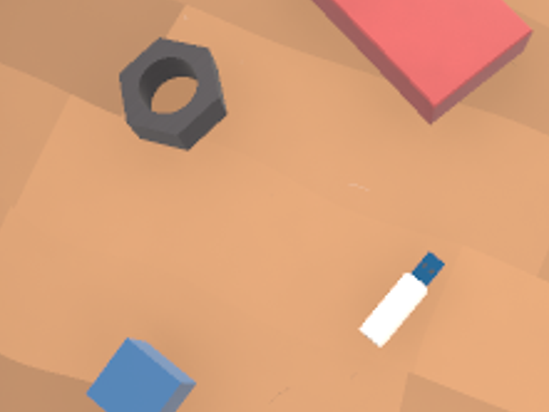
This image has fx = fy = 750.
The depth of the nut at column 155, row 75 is 31 centimetres.
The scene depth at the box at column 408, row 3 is 29 centimetres.
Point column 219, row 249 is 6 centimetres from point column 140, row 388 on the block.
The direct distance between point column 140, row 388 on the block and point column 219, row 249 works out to 6 centimetres.
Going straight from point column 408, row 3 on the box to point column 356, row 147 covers 6 centimetres.
